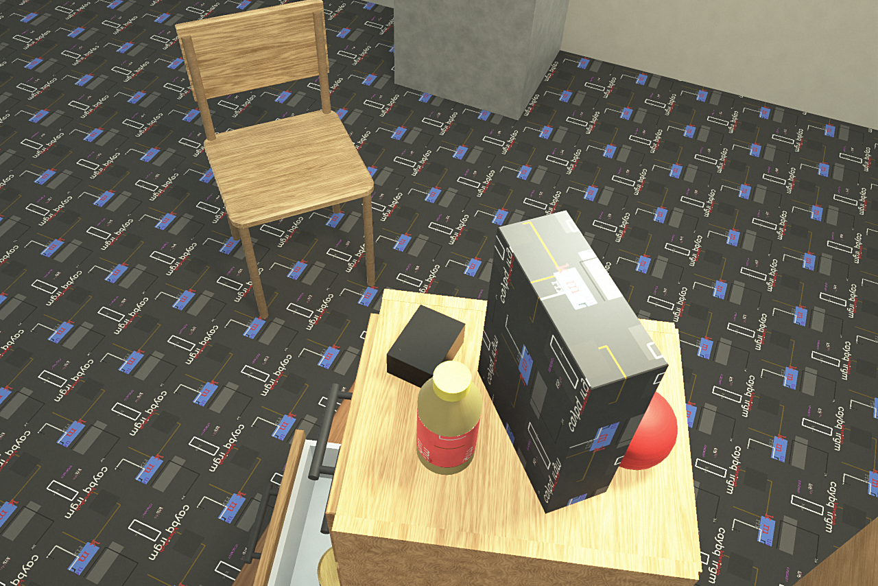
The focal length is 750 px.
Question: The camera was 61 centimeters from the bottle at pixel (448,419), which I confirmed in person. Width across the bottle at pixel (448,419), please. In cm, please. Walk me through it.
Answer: Depth = 61.0 cm (given)
Endpoints: (417, 416), (480, 418)
Span in the image = √((480 - 417)² + (418 - 416)²) = 63 px
Actual span = depth · span in the image / focal length = 61.0 · 63 / 750 = 5.1 cm
